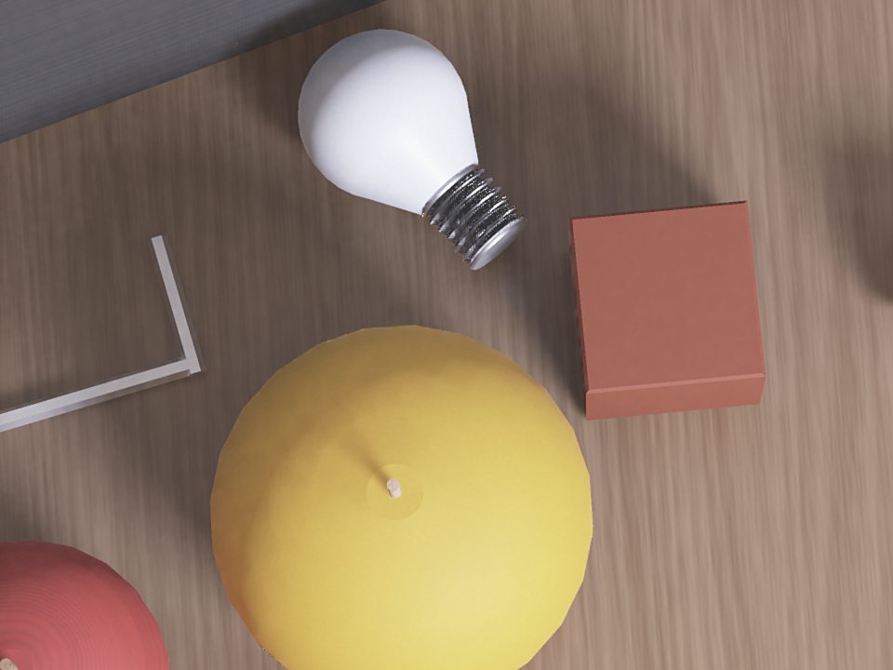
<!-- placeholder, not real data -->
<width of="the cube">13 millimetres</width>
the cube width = 39 millimetres.
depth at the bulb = 1029 millimetres.
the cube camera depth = 1018 millimetres.
